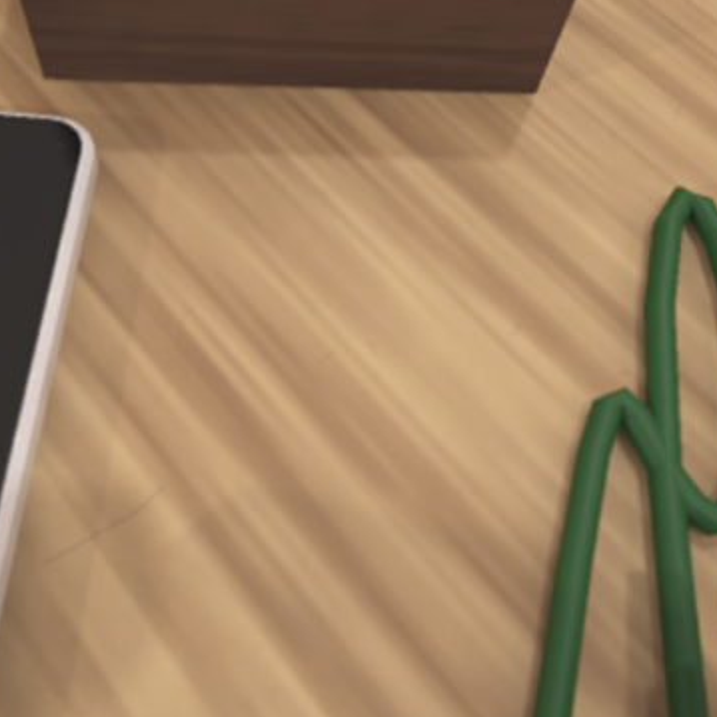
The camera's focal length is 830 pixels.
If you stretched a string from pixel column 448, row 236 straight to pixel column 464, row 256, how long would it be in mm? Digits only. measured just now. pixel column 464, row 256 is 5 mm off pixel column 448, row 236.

5

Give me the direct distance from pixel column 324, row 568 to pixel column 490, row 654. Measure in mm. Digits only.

27

